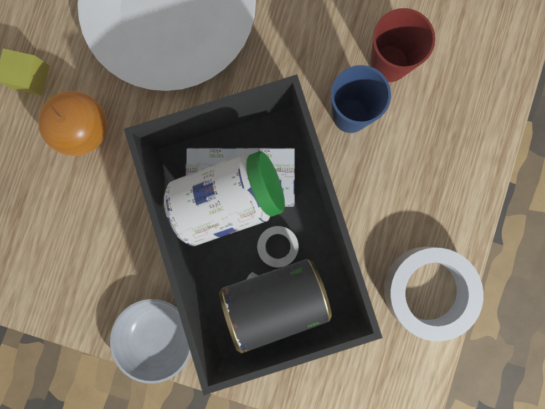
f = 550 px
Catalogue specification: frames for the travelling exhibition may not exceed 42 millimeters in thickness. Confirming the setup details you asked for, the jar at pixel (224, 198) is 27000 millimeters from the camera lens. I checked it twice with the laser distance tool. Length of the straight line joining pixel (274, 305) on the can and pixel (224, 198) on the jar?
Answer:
127 millimeters
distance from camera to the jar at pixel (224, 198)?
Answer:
I think there's been a mix-up: it looks like 550 millimeters, not 27000 millimeters.
